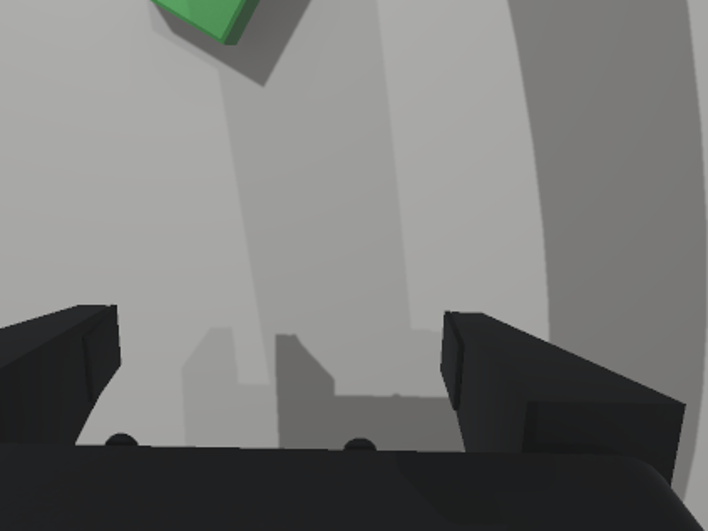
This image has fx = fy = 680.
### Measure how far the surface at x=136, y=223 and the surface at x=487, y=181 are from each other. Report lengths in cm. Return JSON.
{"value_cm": 15.4}

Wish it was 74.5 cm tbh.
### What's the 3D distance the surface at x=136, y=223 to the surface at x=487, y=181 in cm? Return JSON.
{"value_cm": 15.4}

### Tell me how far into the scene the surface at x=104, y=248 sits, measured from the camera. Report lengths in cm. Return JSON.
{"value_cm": 29.6}

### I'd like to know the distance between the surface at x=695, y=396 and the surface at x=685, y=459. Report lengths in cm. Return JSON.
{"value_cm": 3.5}

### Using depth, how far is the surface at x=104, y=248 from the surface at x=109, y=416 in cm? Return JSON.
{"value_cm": 8.4}

